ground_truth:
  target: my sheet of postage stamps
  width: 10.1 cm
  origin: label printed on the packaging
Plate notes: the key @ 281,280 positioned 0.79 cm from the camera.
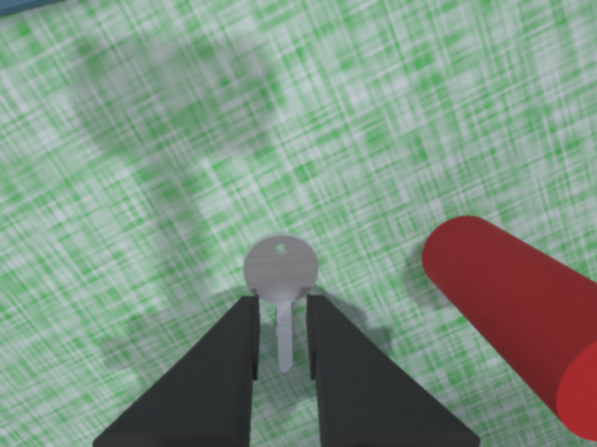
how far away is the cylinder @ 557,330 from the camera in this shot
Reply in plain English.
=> 8.4 cm or so.
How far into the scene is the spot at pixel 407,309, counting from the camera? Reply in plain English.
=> Depth: 14.9 cm.
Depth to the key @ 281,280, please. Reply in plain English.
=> About 13.6 cm, going by the photo. Is 0.79 cm a typo?
